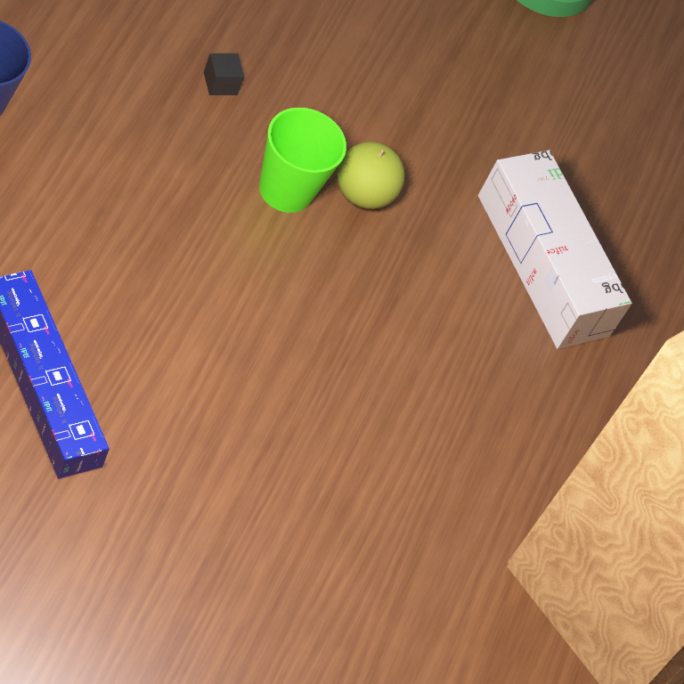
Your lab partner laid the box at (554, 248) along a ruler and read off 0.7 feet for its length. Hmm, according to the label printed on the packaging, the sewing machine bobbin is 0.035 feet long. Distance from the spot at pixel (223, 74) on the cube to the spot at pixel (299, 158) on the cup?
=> I get 0.4 feet.
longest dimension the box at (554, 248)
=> The answer is 0.7 feet.
